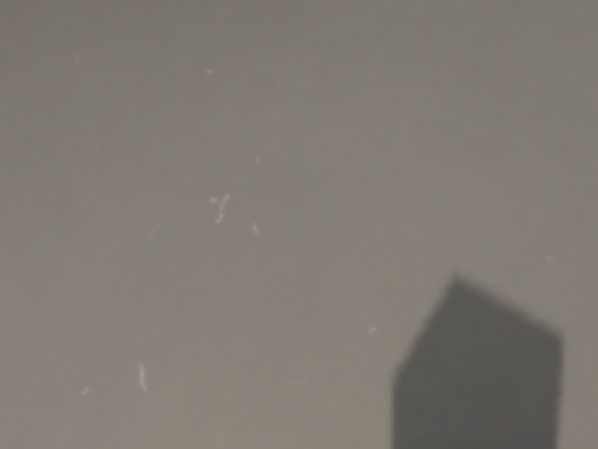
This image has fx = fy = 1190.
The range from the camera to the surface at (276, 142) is 466 millimeters.
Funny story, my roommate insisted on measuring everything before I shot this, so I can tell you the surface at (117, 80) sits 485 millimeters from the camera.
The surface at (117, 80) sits 485 millimeters from the camera.
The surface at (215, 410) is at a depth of 449 millimeters.
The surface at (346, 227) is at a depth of 454 millimeters.
